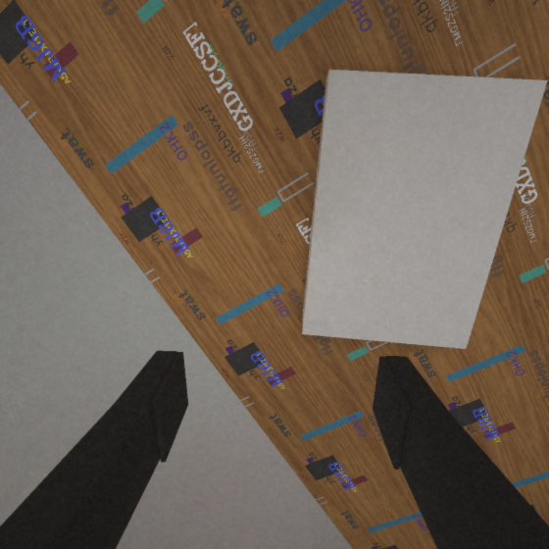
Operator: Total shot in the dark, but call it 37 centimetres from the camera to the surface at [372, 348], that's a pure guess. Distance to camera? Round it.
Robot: Its depth is about 30 centimetres.
